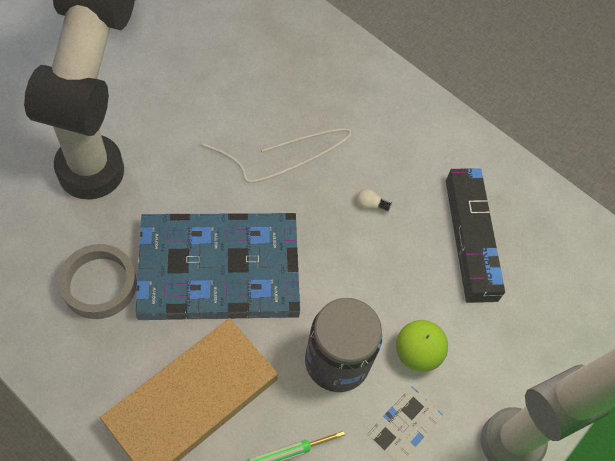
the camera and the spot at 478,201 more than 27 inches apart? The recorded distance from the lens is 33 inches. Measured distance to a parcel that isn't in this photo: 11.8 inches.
Yep
